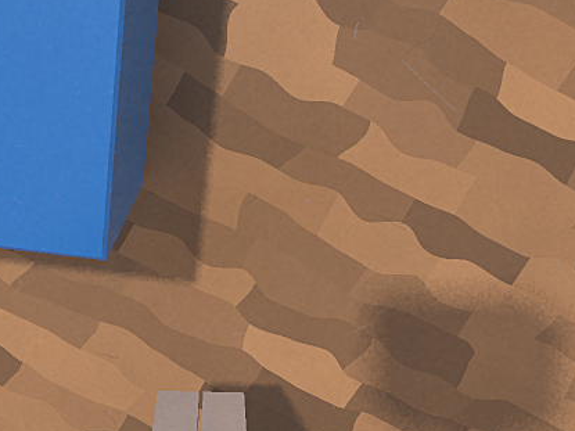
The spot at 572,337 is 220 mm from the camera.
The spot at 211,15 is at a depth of 187 mm.
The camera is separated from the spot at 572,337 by 220 mm.
